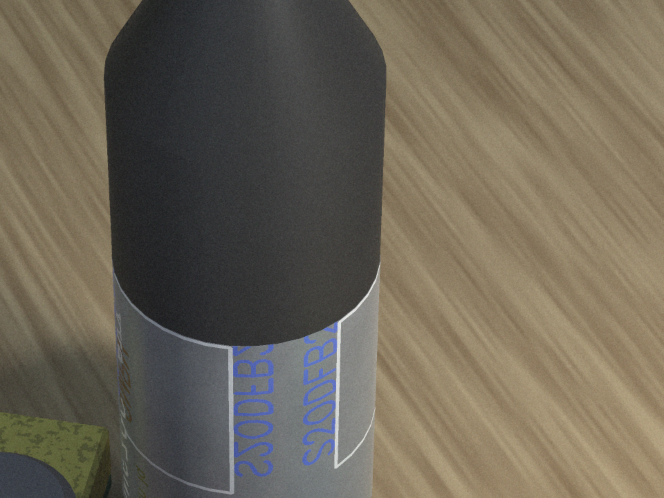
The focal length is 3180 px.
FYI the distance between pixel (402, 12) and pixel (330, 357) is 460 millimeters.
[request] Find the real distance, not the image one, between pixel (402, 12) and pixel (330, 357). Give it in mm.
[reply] 460 millimeters.
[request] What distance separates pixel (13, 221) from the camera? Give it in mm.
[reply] About 1573 millimeters.
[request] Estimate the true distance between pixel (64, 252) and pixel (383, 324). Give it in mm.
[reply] About 163 millimeters.
